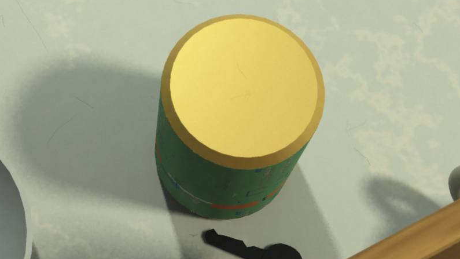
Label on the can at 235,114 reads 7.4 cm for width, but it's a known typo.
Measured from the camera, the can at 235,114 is 43.7 cm away.
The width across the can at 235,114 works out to 7.1 cm.
